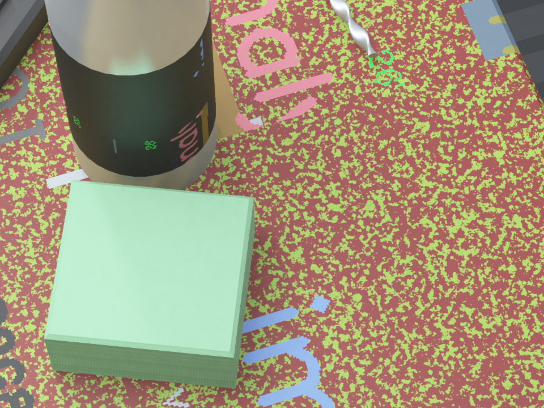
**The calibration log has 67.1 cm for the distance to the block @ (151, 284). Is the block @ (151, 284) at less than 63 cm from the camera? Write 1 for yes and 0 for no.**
0

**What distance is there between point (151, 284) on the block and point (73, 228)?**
3.6 cm

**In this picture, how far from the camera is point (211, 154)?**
72.8 cm

